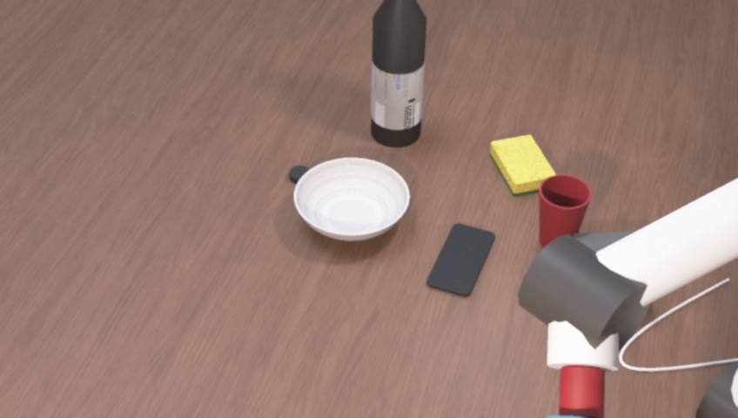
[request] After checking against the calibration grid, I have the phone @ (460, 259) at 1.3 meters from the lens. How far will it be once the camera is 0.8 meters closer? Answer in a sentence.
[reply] That comes to 0.5 meters.
